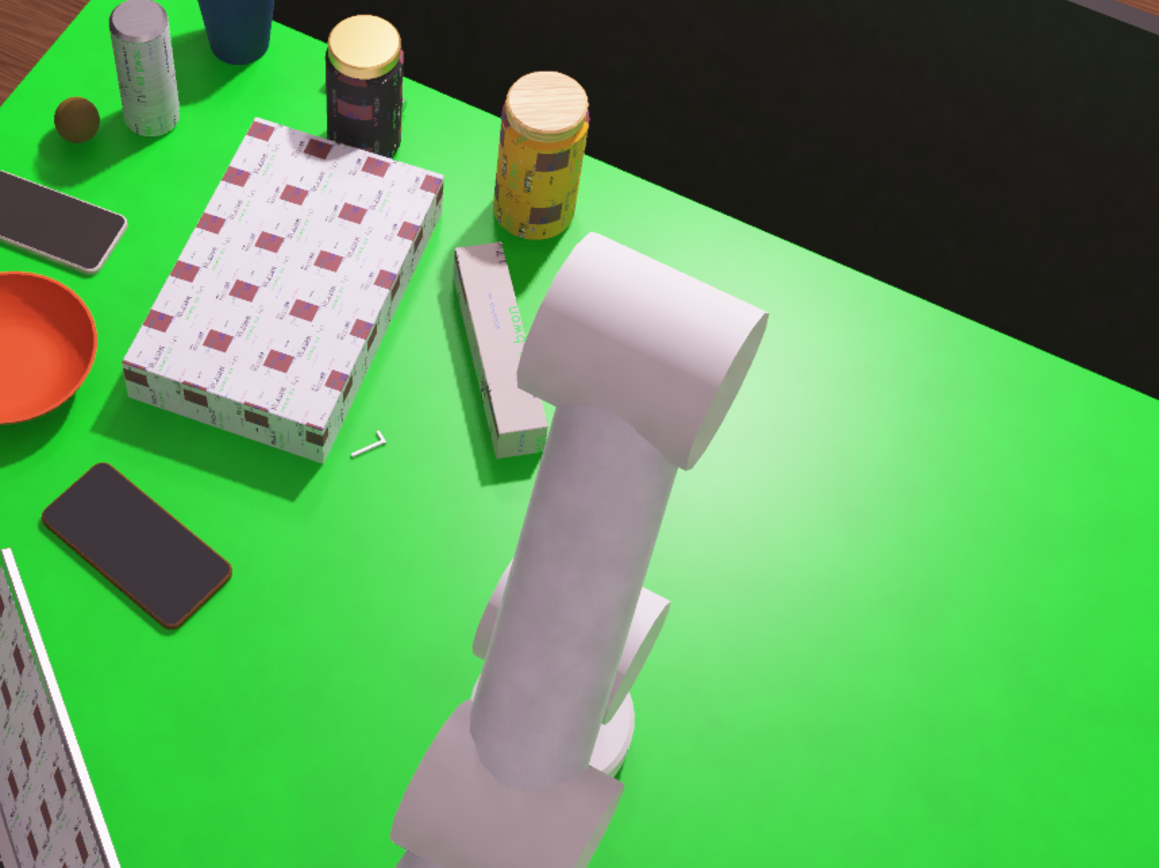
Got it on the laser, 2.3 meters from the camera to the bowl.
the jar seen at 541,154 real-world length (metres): 0.21
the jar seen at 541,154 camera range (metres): 2.22
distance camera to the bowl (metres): 2.3
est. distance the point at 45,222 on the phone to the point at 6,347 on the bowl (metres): 0.19
